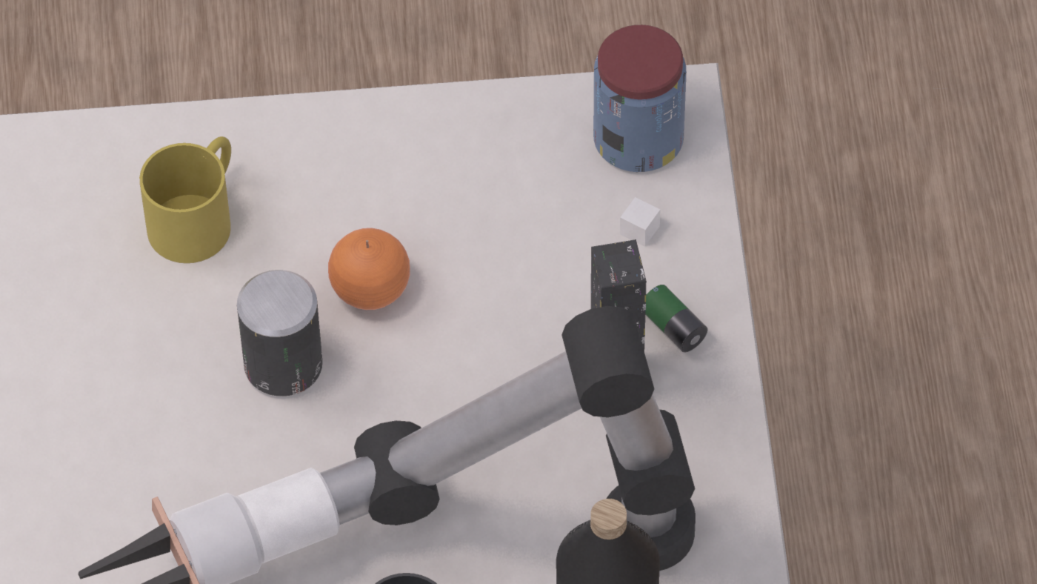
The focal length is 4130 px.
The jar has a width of 0.3 ft.
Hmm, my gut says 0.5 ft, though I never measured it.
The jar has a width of 0.3 ft.
